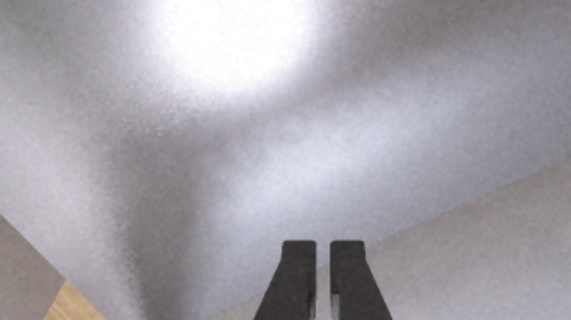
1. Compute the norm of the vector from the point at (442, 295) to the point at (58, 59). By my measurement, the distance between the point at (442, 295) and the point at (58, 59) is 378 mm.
That's given as 378 mm.
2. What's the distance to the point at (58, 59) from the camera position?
Depth: 451 mm.
